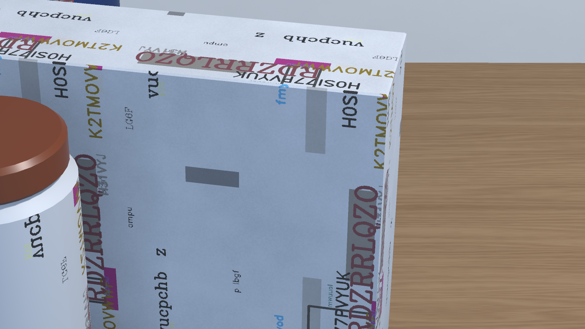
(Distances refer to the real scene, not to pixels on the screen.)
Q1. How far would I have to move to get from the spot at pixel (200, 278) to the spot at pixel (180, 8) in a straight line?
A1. 490 mm

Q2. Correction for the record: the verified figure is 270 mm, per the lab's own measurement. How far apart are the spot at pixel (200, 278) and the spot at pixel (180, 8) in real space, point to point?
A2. 270 mm

